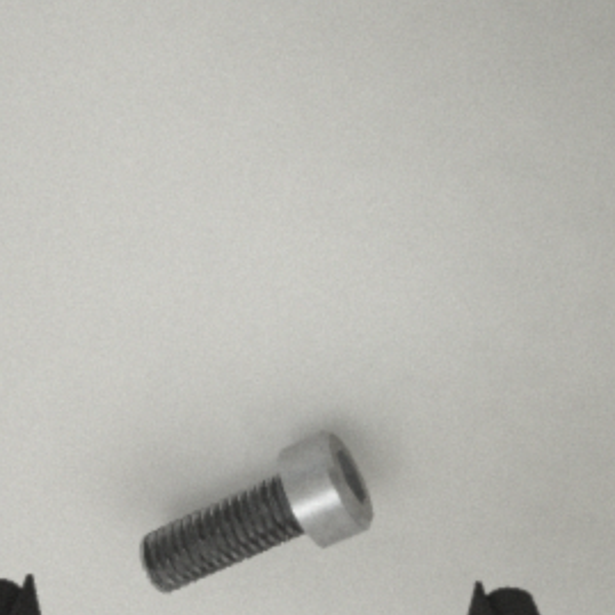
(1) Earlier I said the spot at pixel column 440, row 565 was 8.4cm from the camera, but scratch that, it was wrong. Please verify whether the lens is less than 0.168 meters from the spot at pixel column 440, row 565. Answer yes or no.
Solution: yes
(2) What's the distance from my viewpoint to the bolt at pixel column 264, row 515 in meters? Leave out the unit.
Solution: 0.112
